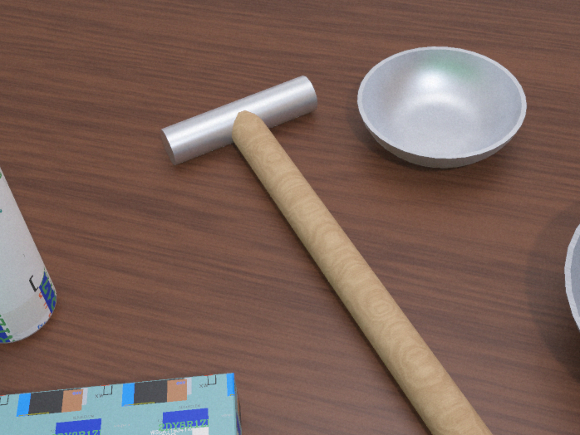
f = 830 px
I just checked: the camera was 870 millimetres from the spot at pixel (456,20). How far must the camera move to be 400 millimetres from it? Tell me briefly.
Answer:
That comes to 470 millimetres.
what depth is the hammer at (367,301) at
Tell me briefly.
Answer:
It's 610 millimetres away.
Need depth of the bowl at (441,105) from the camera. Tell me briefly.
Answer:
It's 779 millimetres away.
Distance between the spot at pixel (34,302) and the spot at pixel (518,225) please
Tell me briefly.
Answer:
Straight line: 392 millimetres.
